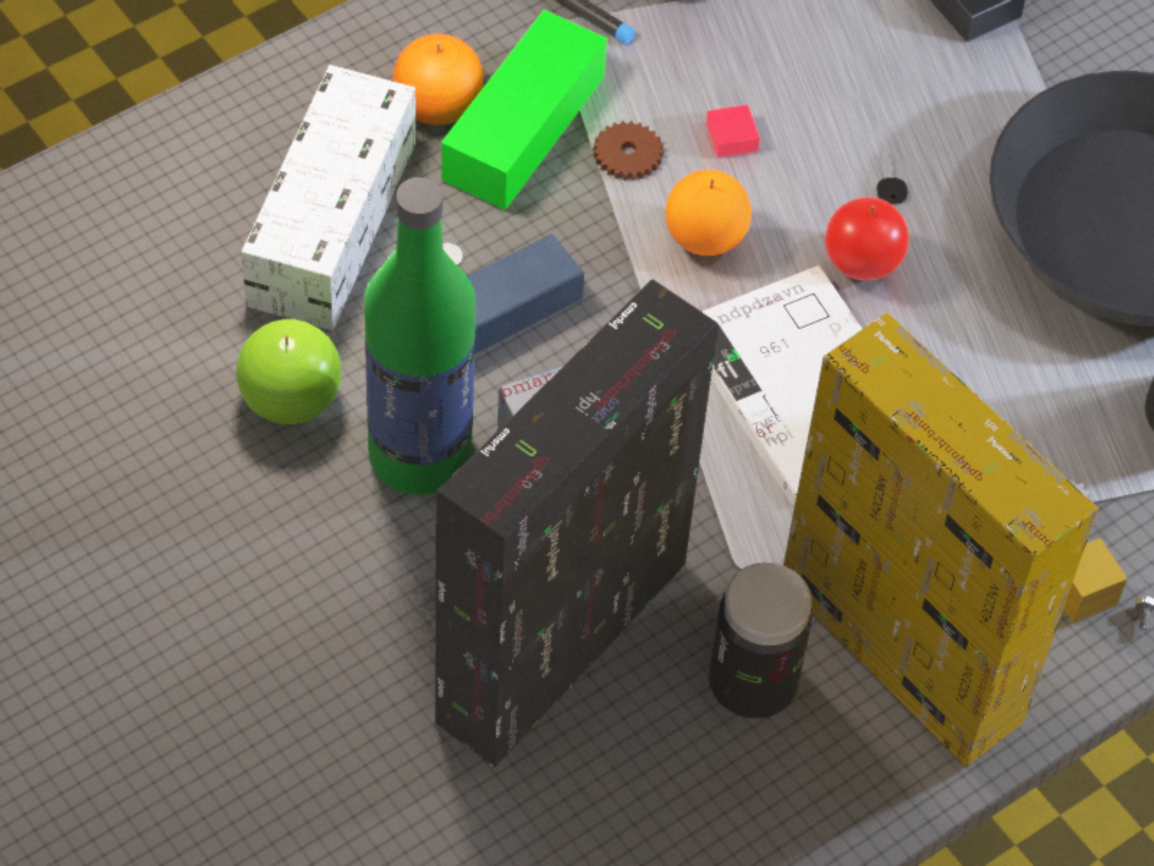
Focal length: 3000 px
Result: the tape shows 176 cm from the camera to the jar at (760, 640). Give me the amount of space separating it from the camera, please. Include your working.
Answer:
Distance from the camera = 176.0 cm (from the question)
Answer: 176.0 cm
